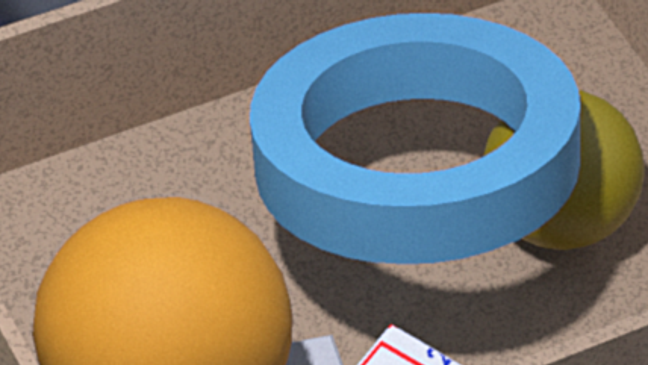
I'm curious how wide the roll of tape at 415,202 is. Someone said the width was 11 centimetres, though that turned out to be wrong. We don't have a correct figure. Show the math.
Depth ≈ 96.8 cm
Endpoints: (252, 139), (579, 139)
Size in pixels = 579 − 252 = 327 px
Focal length ≈ 2910 px
True size = depth × size in pixels ÷ focal length = 96.8 × 327 ÷ 2910 = 10.9 cm
